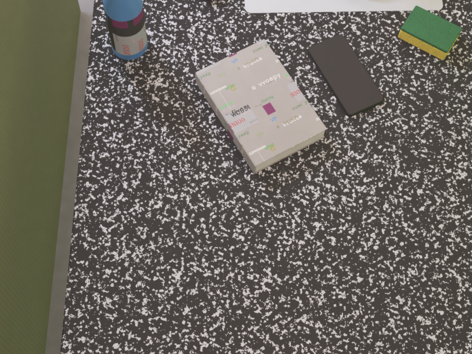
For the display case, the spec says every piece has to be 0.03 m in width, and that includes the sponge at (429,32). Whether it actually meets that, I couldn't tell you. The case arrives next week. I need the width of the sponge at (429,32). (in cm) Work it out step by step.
Depth ≈ 139.5 cm
Endpoints: (406, 20), (453, 44)
Apparent span = √((453 - 406)² + (44 - 20)²) = 53 px
Focal length ≈ 830 px
Actual span = depth · apparent span / focal length = 139.5 · 53 / 830 = 8.9 cm
